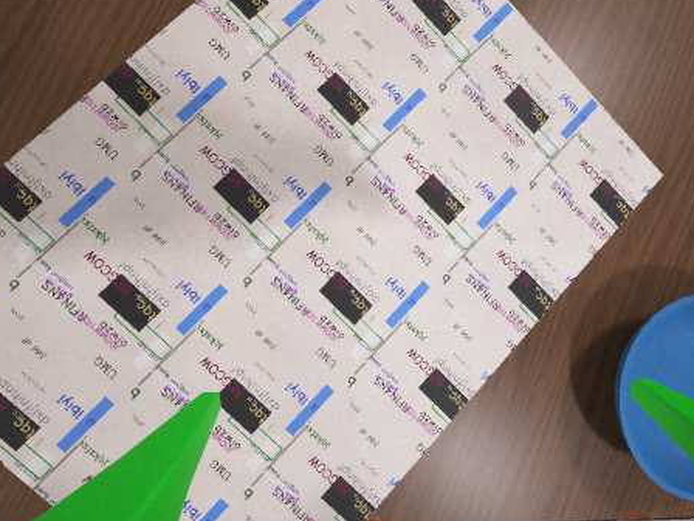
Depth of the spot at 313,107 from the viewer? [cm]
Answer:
18.9 cm.
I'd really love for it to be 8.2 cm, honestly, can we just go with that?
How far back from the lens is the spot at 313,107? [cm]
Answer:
18.9 cm.
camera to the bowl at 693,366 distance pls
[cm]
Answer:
20.7 cm.
